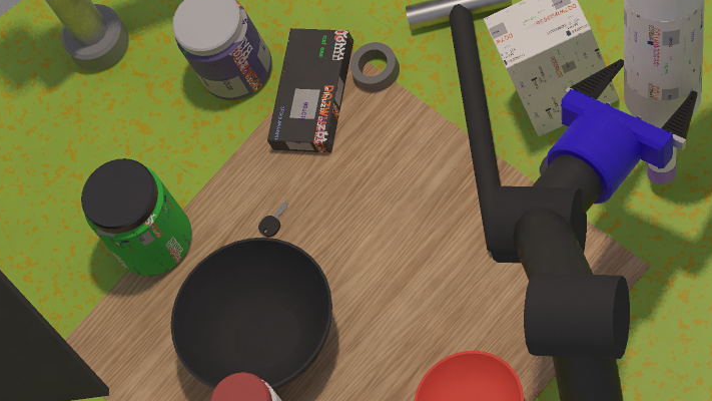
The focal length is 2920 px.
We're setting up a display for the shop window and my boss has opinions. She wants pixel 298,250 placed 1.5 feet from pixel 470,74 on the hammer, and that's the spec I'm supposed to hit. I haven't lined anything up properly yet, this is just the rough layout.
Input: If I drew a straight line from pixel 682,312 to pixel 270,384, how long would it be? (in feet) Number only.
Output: 1.4
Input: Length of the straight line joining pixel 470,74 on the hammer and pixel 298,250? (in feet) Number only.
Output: 0.9
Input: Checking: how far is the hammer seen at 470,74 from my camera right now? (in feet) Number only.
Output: 10.1
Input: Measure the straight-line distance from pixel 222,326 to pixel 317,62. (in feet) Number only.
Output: 1
